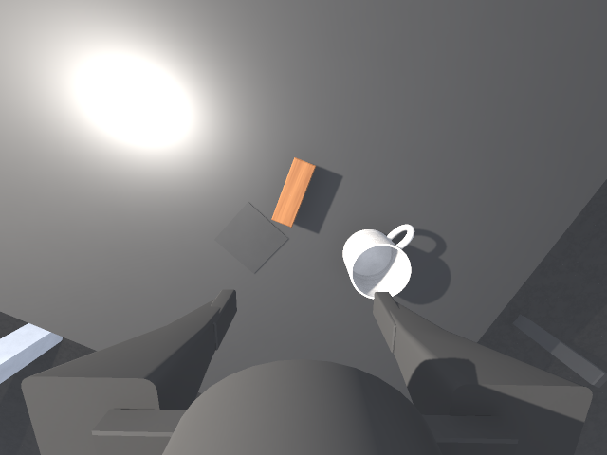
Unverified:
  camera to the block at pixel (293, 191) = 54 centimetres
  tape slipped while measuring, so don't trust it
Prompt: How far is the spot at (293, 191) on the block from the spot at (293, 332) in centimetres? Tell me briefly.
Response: 28 centimetres

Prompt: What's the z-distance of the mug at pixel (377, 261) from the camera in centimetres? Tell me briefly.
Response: Roughly 43 centimetres from the viewpoint.

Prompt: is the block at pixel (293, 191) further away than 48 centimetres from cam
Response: no

